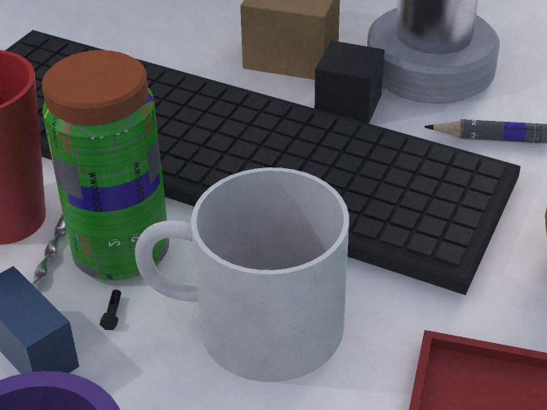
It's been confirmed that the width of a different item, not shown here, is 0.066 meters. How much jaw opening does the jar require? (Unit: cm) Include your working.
Distance ≈ 56.7 cm
Endpoints: (55, 175), (160, 154)
Size in the image = √((160 - 55)² + (175 - 154)²) = 107 px
Focal length ≈ 950 px
True size = distance · size in the image / focal length = 56.7 · 107 / 950 = 6.4 cm
